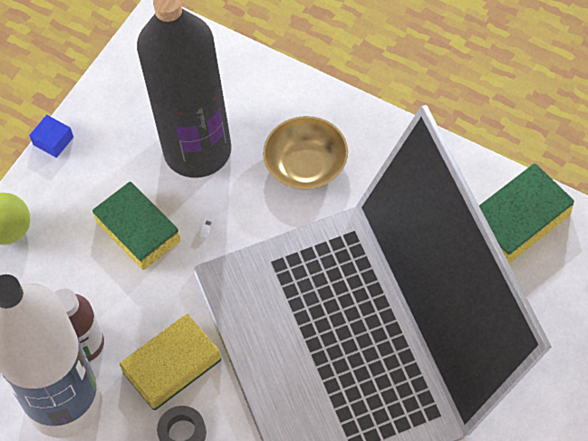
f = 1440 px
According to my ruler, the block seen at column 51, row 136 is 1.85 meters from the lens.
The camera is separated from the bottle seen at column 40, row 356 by 1.48 meters.
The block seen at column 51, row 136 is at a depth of 1.85 meters.
